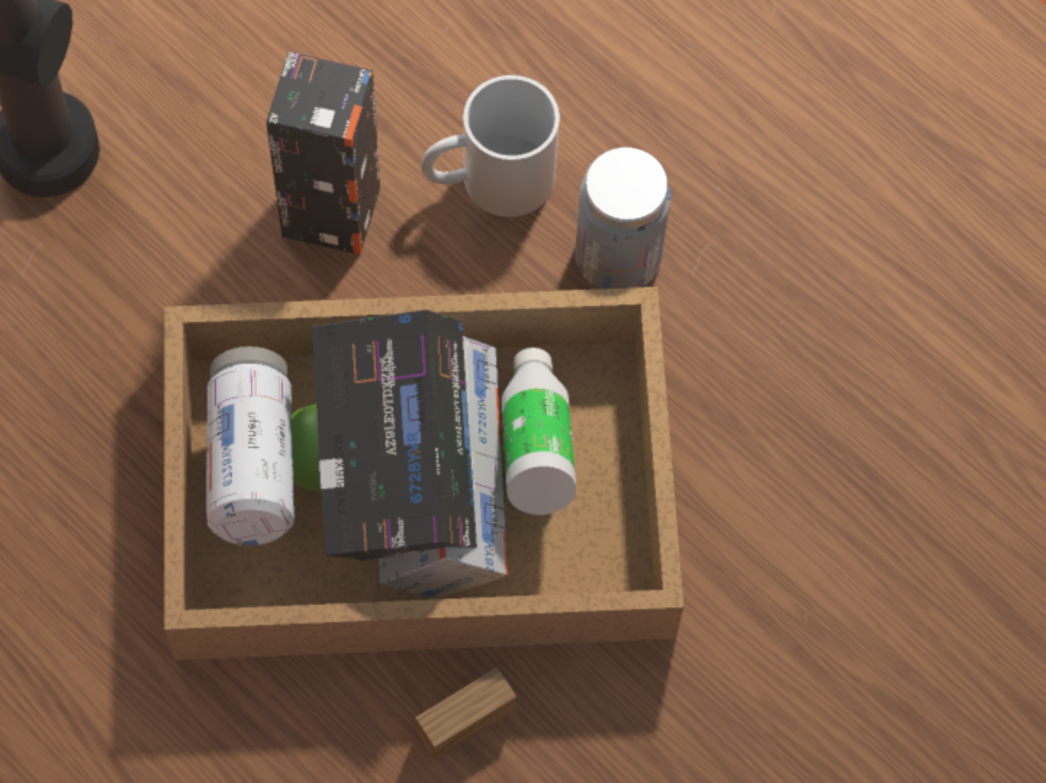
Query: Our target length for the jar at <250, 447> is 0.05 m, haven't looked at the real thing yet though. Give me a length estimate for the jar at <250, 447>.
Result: ~0.15 m
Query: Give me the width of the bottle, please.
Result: ~0.05 m
